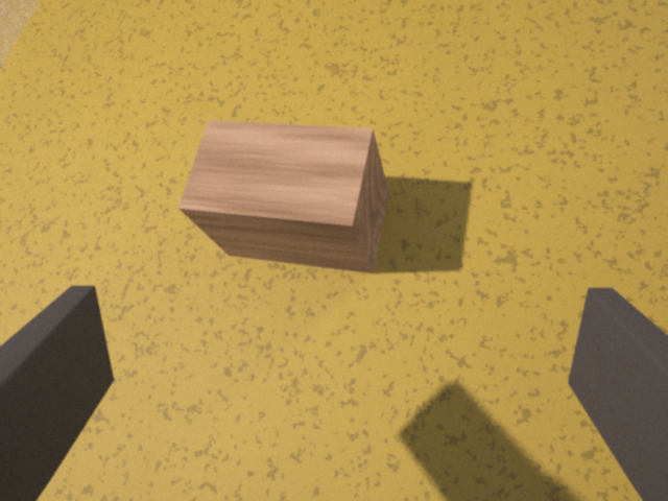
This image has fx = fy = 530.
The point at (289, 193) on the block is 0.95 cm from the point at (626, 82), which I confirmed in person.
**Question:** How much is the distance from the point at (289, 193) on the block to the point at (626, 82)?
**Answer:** Roughly 14 cm. The 0.95 cm figure must have the wrong number or unit.

